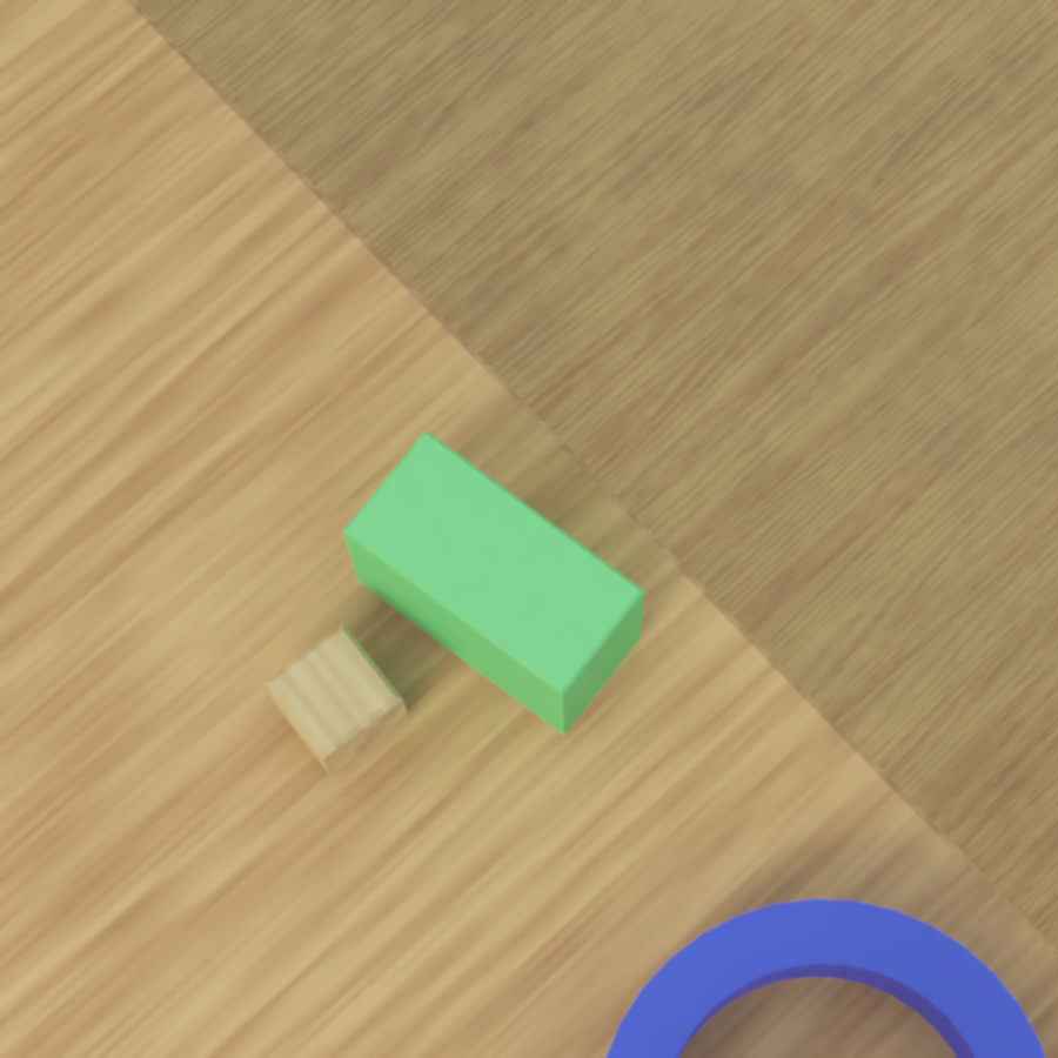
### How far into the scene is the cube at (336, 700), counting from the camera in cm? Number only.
64.8

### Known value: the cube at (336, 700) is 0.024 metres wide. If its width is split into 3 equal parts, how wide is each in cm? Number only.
0.8

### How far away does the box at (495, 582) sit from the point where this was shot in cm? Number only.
64.2

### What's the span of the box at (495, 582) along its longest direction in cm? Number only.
7.3

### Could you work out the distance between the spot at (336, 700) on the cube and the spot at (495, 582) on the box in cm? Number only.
5

